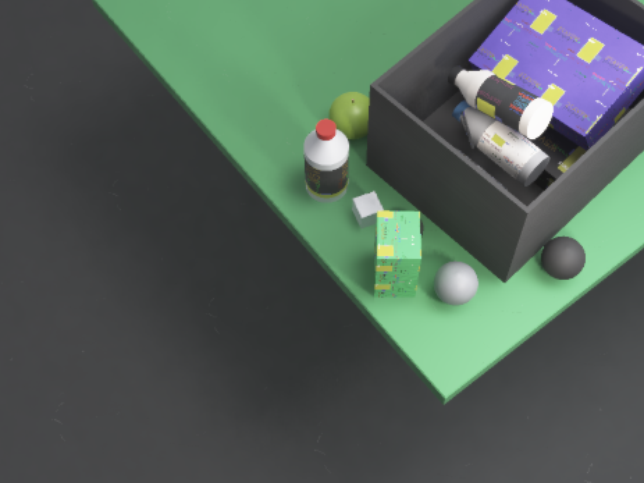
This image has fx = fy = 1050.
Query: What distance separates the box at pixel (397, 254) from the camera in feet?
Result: 4.9
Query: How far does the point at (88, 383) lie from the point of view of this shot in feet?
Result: 7.3
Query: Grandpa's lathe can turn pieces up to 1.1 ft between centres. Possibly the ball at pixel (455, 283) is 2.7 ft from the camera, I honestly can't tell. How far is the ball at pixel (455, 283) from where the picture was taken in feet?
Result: 5.1
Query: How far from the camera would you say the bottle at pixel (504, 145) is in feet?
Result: 5.1
